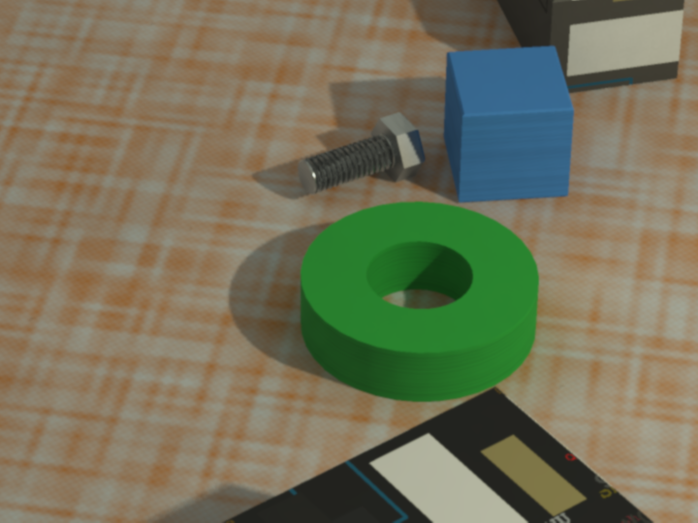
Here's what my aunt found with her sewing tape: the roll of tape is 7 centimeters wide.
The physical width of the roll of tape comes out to 7 centimeters.
